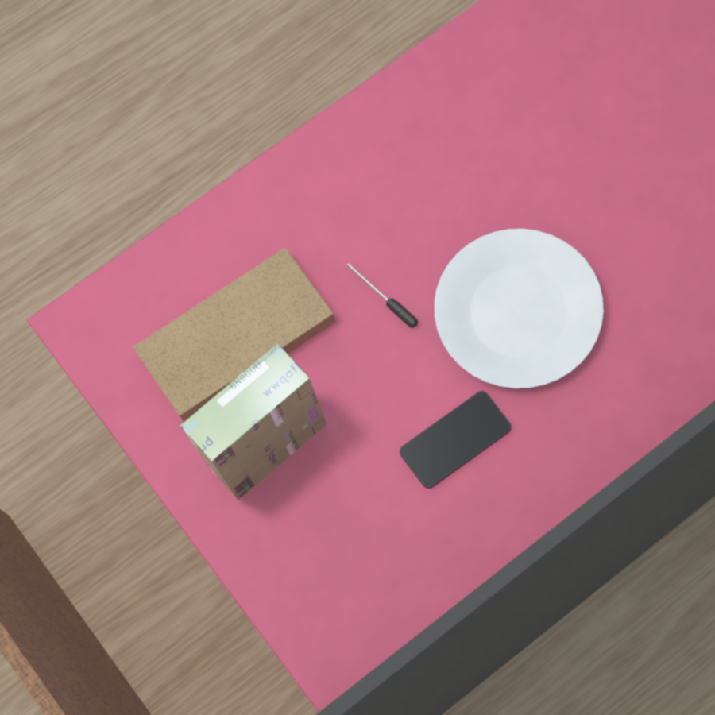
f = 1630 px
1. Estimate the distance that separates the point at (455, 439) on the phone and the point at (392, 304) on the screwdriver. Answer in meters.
Around 0.22 m
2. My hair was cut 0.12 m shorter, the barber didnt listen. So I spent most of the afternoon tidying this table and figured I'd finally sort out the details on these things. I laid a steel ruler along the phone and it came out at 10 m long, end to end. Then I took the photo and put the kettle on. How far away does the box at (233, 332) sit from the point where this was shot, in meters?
Around 2.3 m
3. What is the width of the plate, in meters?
Around 0.24 m
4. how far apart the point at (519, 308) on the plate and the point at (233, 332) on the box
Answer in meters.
Around 0.41 m
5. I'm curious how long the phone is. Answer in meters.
10 m can't be right. It looks like about 0.15 m.
